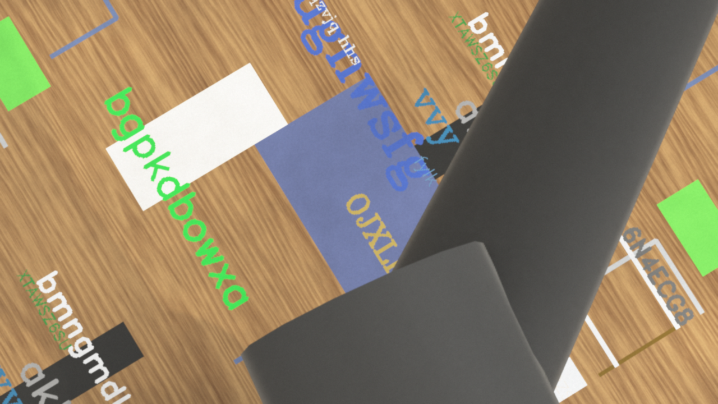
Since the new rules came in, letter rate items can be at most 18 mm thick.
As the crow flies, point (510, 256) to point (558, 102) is 53 mm.
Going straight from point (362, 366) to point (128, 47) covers 412 mm.
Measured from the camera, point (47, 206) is 778 mm away.
